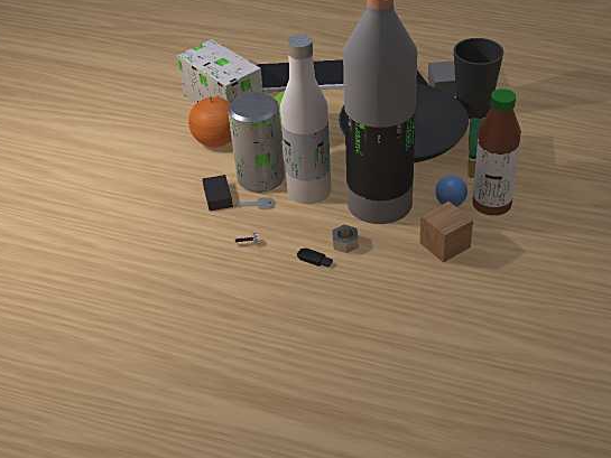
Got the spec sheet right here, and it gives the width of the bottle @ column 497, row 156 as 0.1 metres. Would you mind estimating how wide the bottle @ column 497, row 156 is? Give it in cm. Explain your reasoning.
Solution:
True size ≈ 10.0 cm (as stated)
No estimate is needed, so the answer is 10.0 cm.
